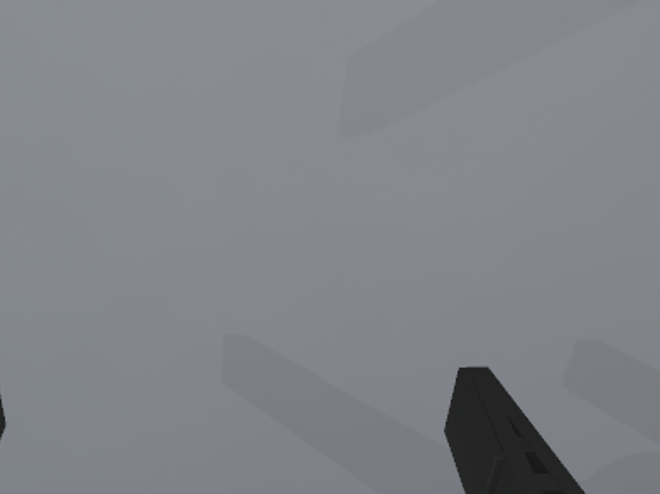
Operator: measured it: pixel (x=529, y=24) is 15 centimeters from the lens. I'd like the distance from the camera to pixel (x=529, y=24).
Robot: 15 centimeters
